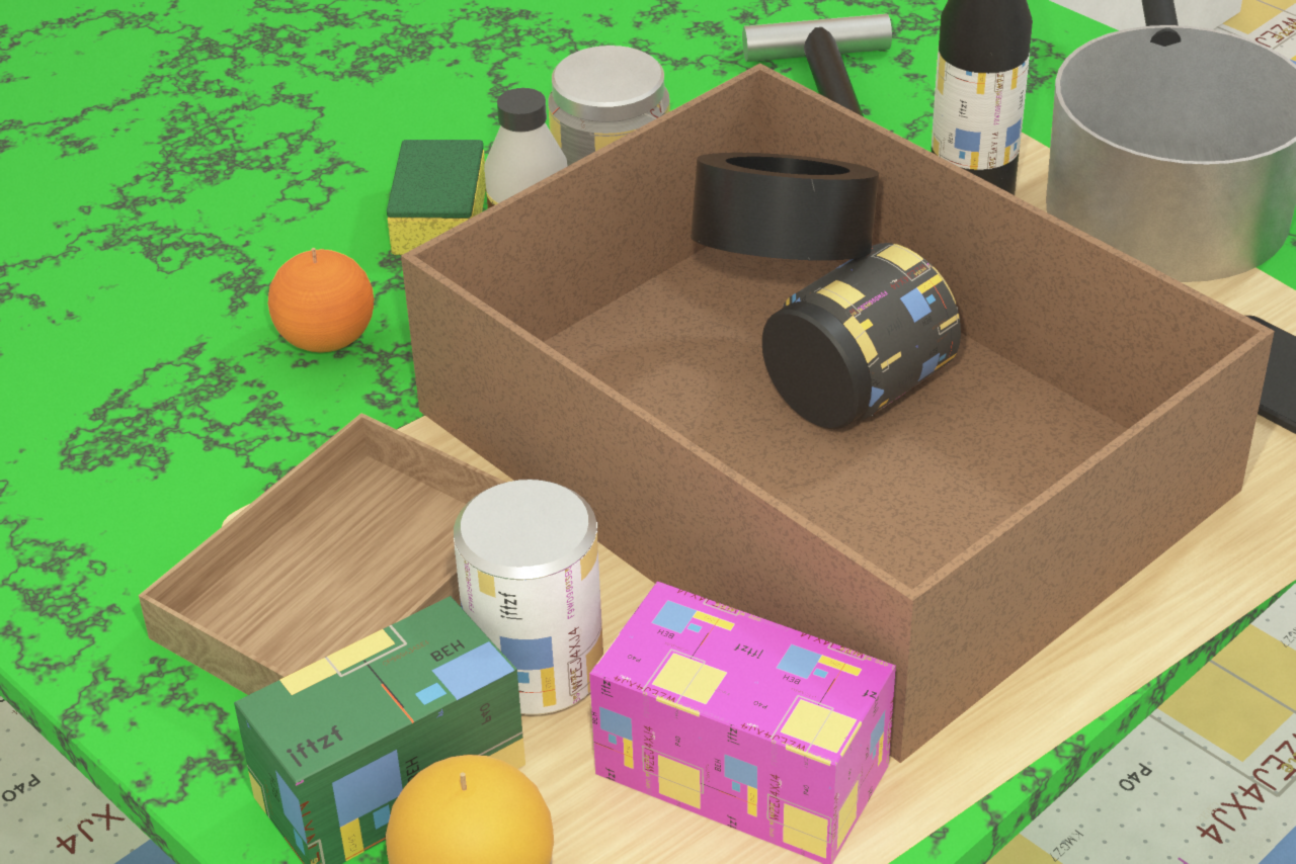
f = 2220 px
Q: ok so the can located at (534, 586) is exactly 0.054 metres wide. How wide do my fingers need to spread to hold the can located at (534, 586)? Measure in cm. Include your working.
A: Physical size ≈ 5.4 cm (as stated)
So the width is 5.4 cm.
